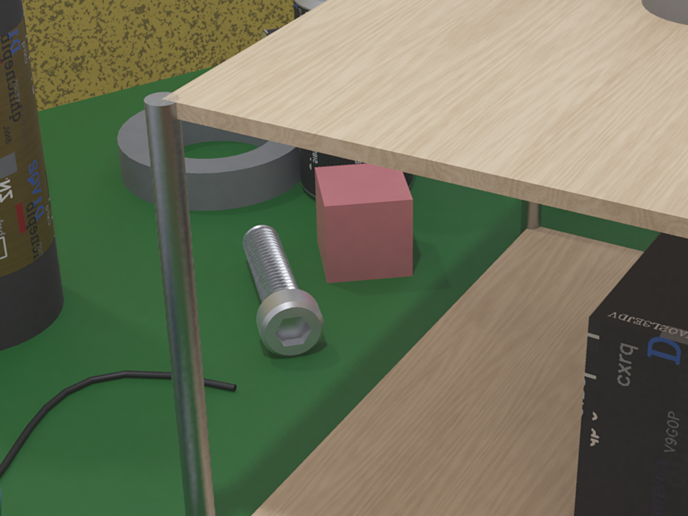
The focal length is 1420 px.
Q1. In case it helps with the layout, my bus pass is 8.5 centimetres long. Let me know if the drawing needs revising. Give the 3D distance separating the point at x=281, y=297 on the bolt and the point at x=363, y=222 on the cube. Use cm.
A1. 7.7 centimetres

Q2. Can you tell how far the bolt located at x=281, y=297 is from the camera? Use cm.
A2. 67.2 centimetres

